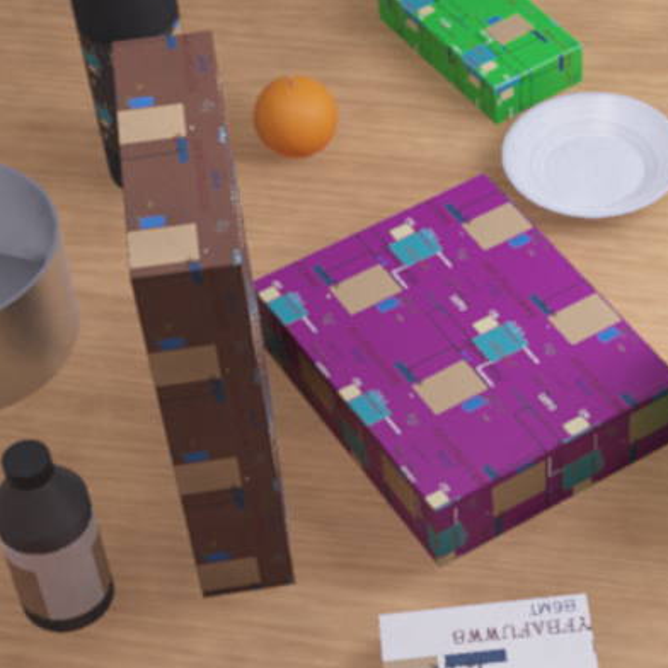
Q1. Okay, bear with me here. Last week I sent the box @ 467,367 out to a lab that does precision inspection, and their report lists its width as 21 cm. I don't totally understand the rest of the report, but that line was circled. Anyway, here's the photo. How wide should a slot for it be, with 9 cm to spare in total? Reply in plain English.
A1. That would be 30 cm.

